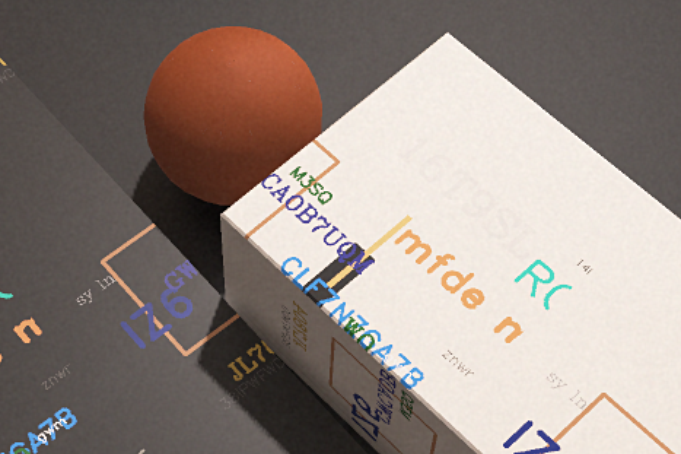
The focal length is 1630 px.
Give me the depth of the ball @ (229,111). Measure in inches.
19.2 inches
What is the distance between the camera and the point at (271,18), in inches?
22.5 inches
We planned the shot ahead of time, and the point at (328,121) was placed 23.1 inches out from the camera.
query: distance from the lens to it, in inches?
23.1 inches
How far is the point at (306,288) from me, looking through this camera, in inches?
19 inches
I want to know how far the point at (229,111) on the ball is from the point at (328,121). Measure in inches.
2.9 inches
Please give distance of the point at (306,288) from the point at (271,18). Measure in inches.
6.3 inches
